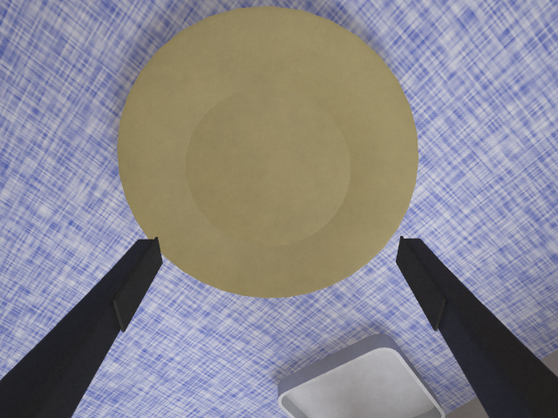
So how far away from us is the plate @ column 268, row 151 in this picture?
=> The depth is 289 mm.
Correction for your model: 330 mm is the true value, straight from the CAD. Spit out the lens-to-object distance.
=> That's given as 330 mm.
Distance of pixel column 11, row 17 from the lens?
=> 289 mm.
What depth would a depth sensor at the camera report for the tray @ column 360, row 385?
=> The depth is 468 mm.
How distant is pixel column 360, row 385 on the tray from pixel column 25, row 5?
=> 587 mm
